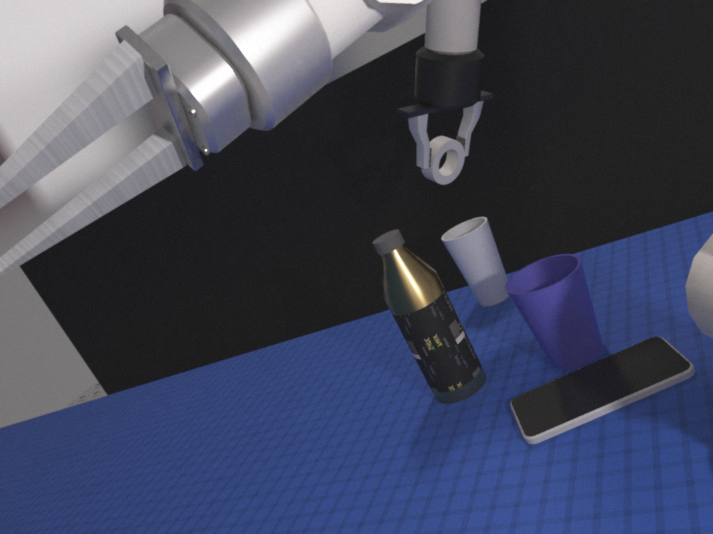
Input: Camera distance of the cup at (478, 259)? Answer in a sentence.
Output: The distance between the lens and the cup at (478, 259) is 820 mm.
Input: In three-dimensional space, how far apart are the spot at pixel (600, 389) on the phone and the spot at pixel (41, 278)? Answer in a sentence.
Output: The distance from the spot at pixel (600, 389) on the phone to the spot at pixel (41, 278) is 1633 mm.
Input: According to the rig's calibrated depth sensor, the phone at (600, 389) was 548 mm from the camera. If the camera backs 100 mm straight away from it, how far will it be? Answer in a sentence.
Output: It works out to 648 mm.
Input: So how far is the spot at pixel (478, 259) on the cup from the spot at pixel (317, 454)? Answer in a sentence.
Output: A straight line from the spot at pixel (478, 259) on the cup to the spot at pixel (317, 454) would be 317 mm long.
